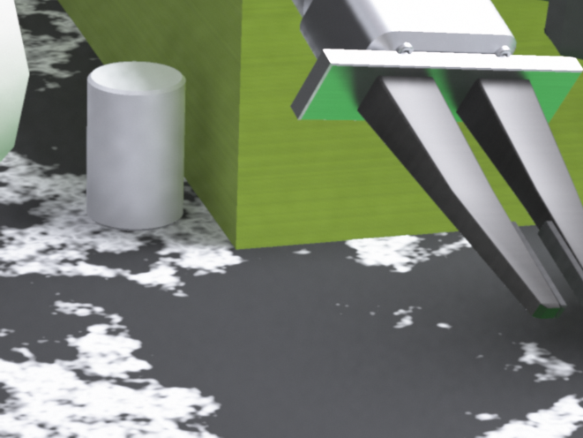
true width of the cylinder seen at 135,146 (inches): 1.4
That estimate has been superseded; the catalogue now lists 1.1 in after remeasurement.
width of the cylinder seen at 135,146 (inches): 1.1
